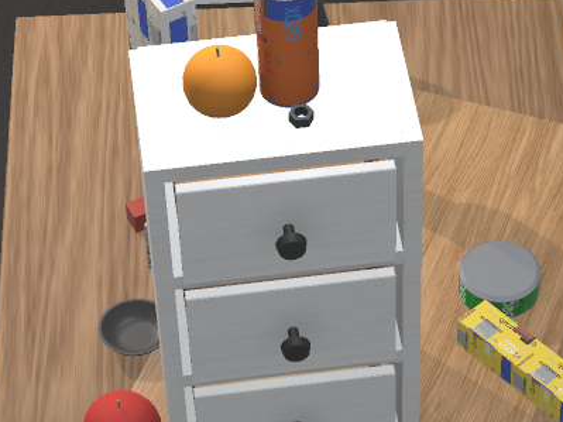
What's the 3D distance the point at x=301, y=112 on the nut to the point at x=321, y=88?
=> 0.04 metres
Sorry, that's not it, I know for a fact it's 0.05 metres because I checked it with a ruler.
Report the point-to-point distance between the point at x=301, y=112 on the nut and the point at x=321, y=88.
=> 0.05 metres
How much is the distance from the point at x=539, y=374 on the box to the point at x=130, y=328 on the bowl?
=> 0.57 metres
